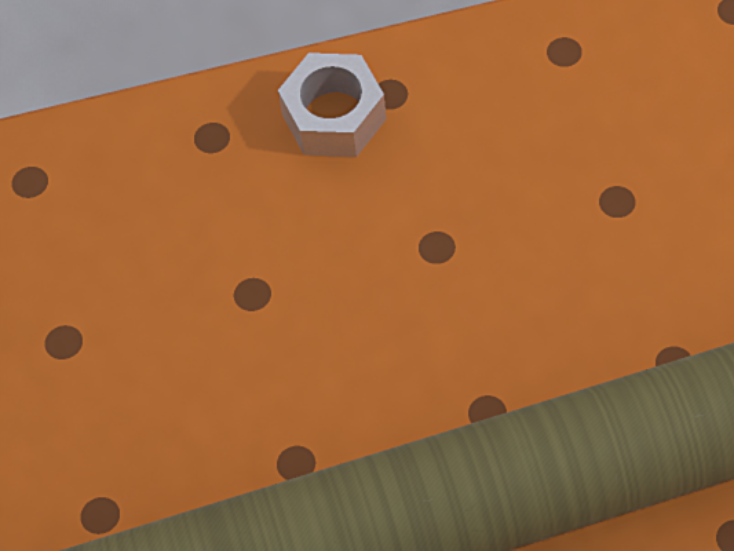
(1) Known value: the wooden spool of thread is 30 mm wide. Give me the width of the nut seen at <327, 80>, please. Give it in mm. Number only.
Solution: 22
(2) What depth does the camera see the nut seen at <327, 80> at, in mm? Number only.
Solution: 521
